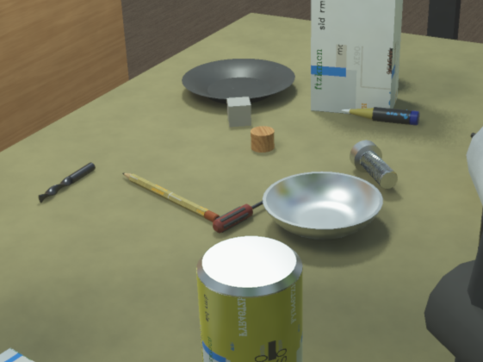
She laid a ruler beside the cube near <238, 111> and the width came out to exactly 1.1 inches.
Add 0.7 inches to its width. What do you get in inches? 1.8 inches.
